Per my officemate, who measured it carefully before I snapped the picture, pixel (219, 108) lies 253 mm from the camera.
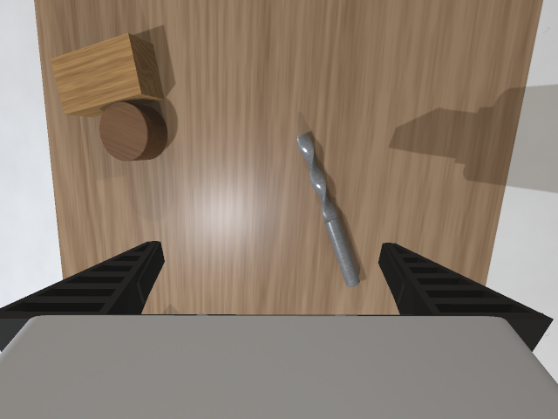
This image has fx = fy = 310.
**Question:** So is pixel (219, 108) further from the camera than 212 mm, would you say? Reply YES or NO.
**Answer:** YES

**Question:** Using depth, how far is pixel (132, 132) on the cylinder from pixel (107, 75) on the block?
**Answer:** Around 46 mm

